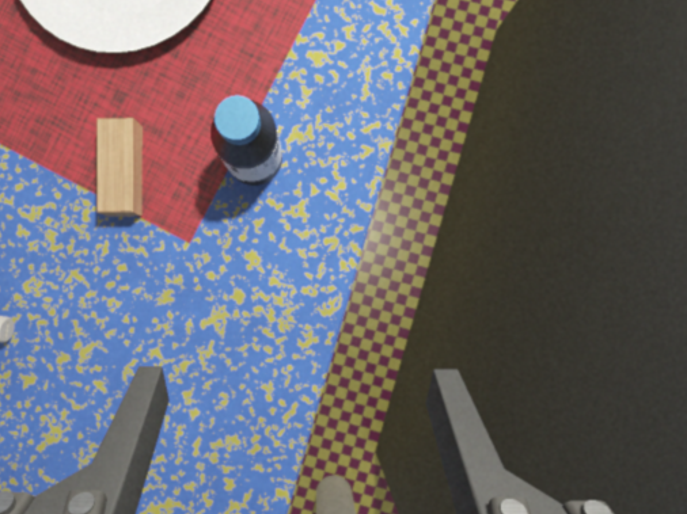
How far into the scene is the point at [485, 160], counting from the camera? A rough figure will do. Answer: 102 cm
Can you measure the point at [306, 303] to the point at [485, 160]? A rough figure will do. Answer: 71 cm
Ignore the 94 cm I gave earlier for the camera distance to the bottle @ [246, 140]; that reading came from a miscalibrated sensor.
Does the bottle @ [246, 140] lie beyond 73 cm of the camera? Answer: no
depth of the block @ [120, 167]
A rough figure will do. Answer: 40 cm
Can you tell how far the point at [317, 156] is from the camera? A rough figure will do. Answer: 44 cm
